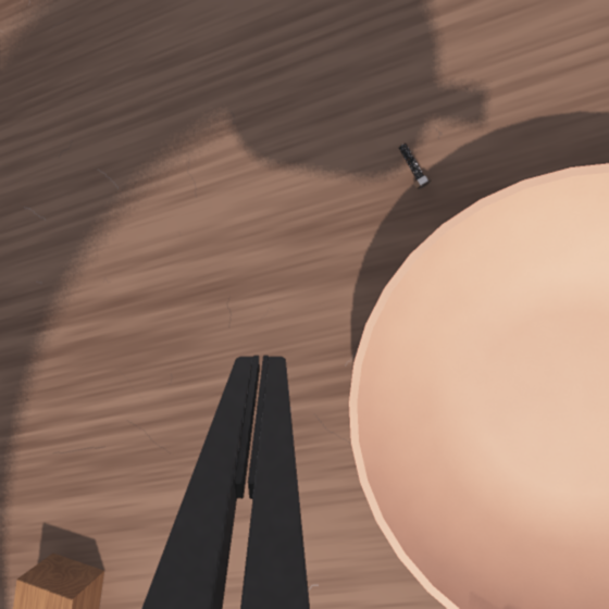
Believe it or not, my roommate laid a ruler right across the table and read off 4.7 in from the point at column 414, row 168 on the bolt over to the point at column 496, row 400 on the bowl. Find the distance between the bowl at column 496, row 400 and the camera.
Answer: ~8.5 in
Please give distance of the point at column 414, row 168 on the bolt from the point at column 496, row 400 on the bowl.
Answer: 4.7 in
